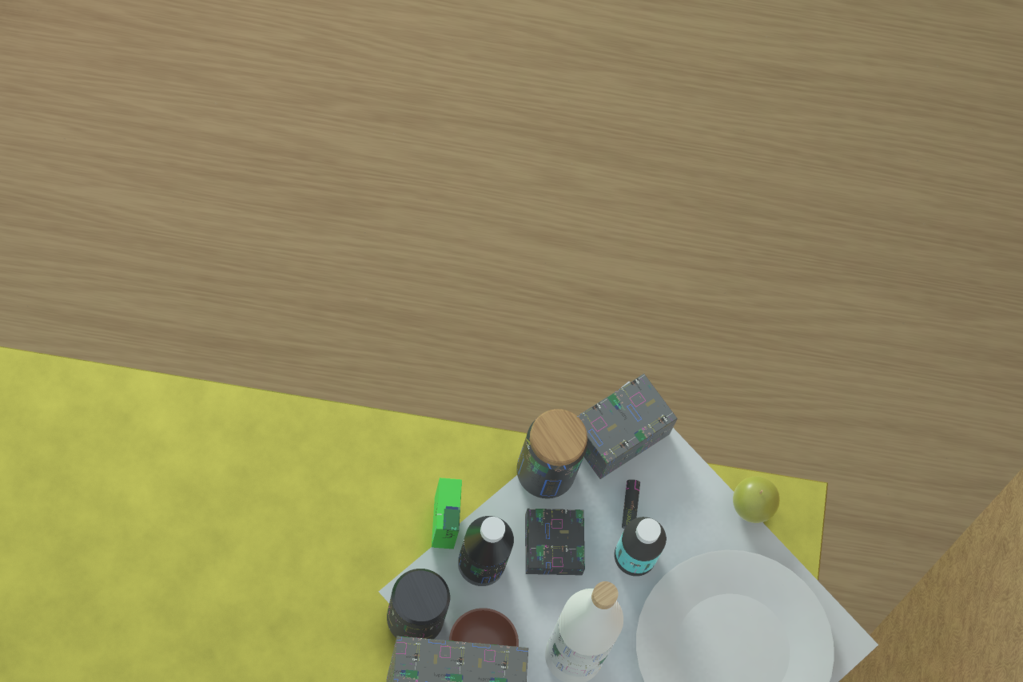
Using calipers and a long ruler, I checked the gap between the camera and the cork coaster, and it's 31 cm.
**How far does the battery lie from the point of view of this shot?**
347 cm

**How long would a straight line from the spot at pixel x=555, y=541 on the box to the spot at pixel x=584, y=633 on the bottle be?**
25 cm

